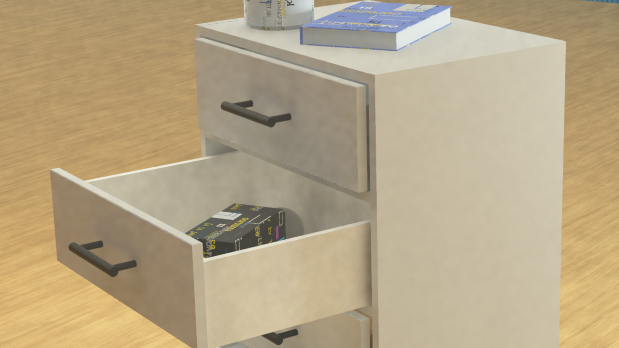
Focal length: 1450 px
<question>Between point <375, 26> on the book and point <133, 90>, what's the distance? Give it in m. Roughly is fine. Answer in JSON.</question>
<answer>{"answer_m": 2.3}</answer>
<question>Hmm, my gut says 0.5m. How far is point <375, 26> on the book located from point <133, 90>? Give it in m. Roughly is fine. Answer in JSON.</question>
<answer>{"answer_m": 2.3}</answer>
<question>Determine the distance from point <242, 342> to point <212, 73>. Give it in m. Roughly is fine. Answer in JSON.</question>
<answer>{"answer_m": 0.3}</answer>
